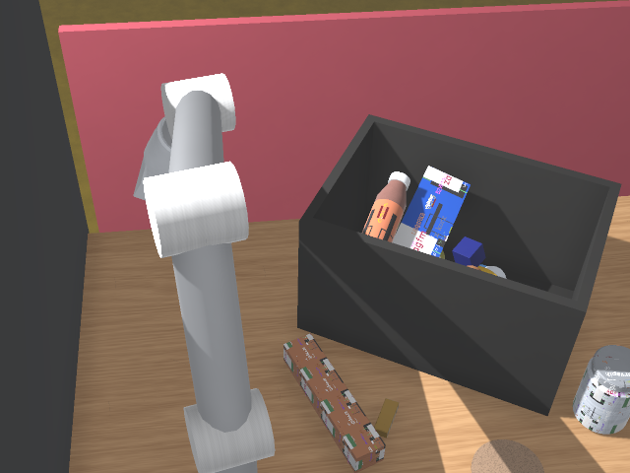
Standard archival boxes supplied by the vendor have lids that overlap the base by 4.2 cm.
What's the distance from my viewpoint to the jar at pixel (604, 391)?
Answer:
About 113.3 cm.
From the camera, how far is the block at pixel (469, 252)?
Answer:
It's roughly 120.4 cm from the lens.
